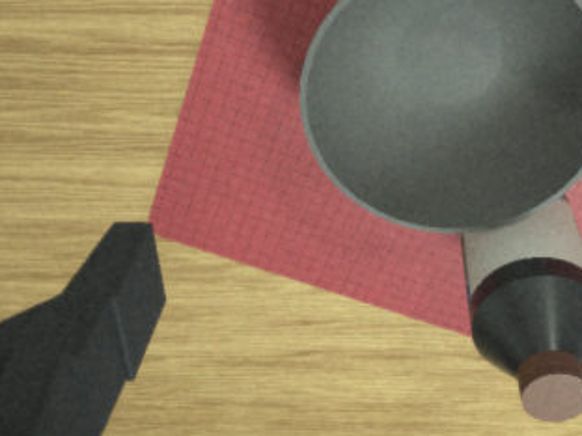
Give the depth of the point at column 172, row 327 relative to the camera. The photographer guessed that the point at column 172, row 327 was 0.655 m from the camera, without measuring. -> 0.498 m
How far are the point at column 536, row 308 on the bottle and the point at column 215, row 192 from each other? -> 0.201 m
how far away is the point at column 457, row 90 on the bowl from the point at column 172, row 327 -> 0.257 m
